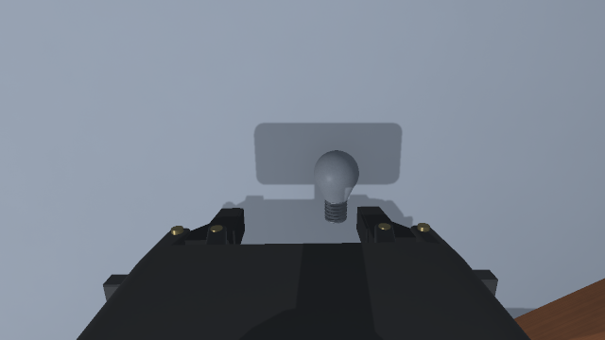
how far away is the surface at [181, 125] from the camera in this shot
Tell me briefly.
Close to 203 millimetres.
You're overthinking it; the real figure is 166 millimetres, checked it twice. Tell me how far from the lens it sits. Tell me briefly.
It's 166 millimetres away.
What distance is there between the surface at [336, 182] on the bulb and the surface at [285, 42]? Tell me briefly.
It comes to 68 millimetres.
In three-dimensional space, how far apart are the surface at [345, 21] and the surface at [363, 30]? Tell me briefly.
Straight line: 9 millimetres.
